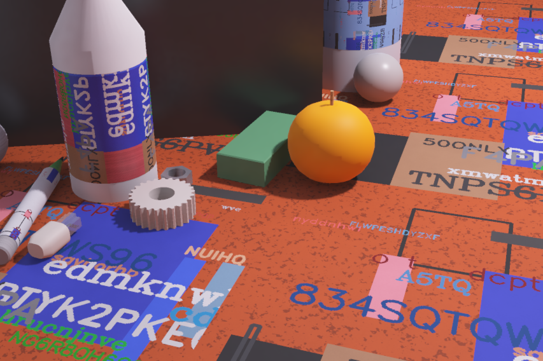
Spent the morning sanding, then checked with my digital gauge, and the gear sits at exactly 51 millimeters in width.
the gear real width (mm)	51
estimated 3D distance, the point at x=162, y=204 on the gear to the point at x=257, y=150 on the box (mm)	106
